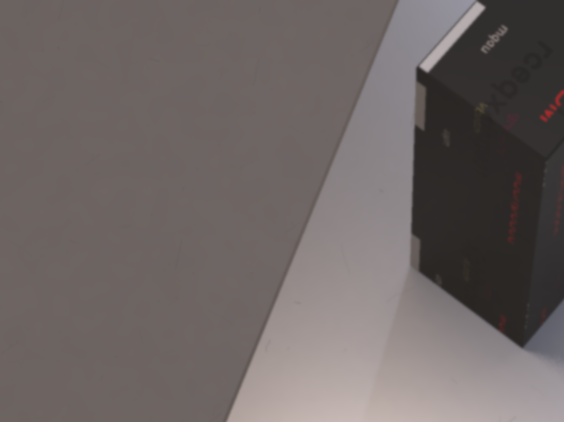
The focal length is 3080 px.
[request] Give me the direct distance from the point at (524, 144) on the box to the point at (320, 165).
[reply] 1105 mm
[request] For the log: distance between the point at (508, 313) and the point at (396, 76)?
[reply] 140 mm
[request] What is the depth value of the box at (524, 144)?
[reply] Close to 1175 mm.
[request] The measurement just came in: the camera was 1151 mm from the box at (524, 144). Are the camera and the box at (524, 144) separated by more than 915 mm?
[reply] yep
